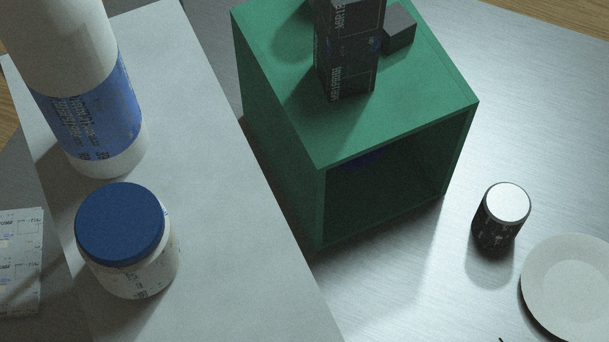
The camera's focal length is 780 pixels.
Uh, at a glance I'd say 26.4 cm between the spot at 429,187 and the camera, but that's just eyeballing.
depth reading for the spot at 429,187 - 132.6 cm
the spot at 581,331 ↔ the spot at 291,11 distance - 66.3 cm
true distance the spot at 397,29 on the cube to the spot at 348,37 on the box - 14.6 cm
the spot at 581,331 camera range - 121.3 cm
